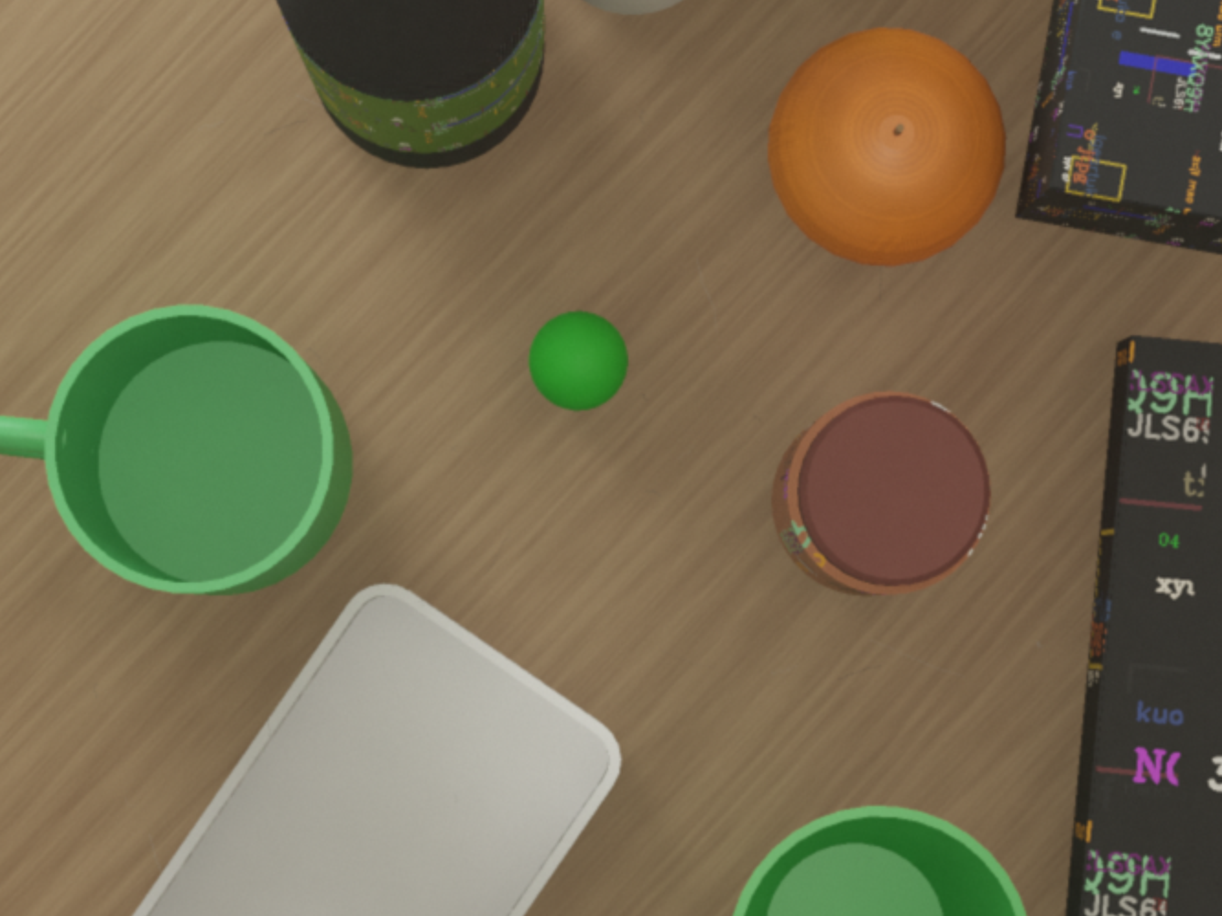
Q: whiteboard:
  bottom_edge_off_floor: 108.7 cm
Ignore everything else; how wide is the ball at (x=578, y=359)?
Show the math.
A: Distance ≈ 111.8 cm
Opposite edges: (530, 360), (627, 360)
Size in pixels = 627 - 530 = 97 px
Focal length ≈ 3550 px
Physical size = distance * size in pixels / focal length = 111.8 * 97 / 3550 = 3.1 cm
